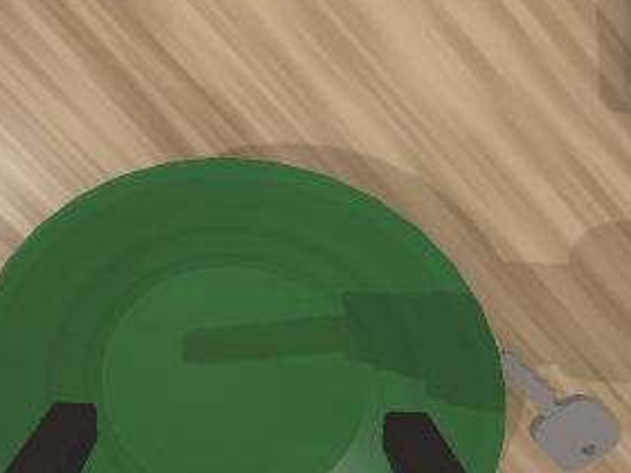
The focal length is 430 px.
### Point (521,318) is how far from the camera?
5.6 inches

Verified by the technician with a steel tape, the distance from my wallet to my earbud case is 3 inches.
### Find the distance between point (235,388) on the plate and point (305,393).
0.9 inches

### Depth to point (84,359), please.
4.9 inches

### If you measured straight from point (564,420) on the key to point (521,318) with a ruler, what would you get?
1.4 inches

